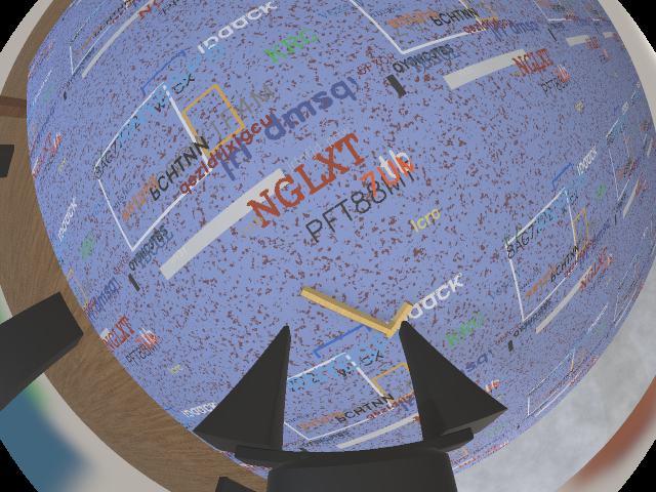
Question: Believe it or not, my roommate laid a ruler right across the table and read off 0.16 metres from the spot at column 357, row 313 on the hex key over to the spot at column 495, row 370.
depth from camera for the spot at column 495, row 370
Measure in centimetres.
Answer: 16 cm

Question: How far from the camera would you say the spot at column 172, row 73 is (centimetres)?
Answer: 10.5 cm

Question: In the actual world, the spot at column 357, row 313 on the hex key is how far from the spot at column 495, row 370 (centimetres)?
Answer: 16 cm

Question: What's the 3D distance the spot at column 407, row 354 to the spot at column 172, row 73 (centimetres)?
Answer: 22 cm

